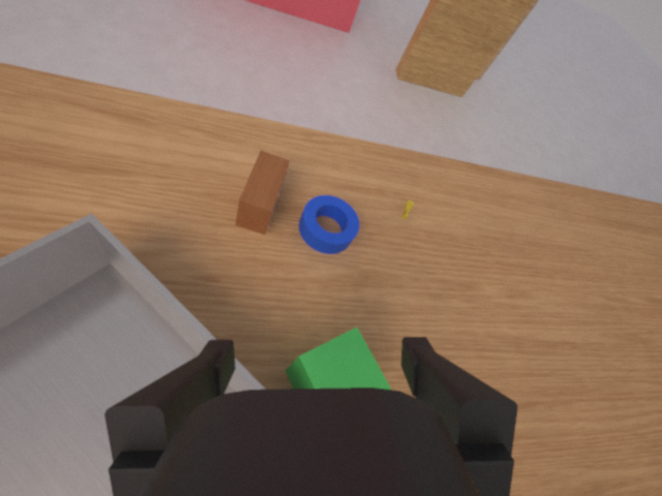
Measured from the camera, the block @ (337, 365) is 0.22 meters away.
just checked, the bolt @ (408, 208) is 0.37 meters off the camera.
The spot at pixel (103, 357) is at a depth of 0.22 meters.
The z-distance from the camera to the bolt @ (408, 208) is 0.37 meters.
